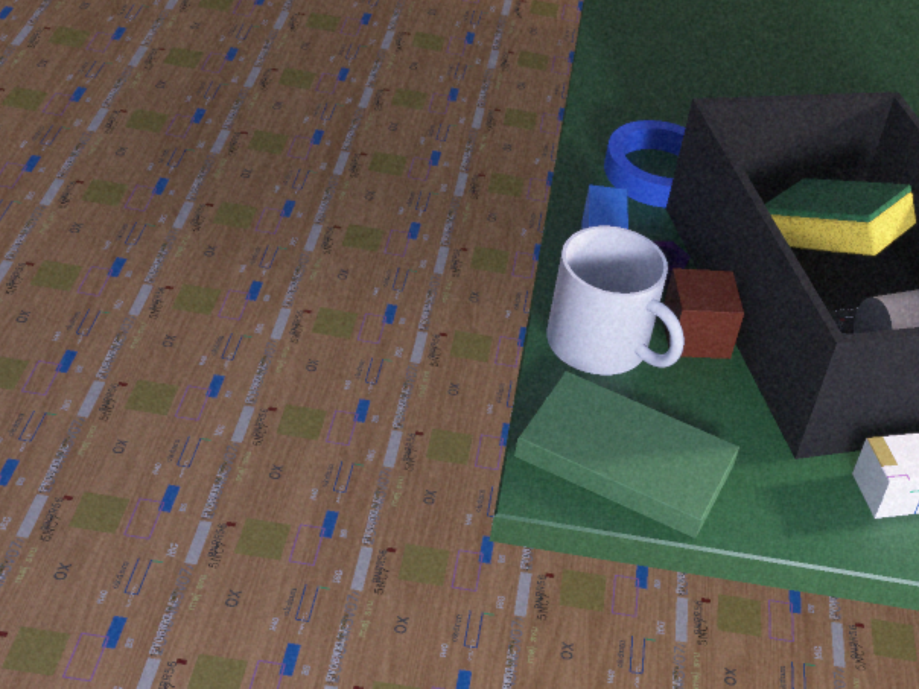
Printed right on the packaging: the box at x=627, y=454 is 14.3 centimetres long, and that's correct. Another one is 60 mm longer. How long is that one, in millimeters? 203
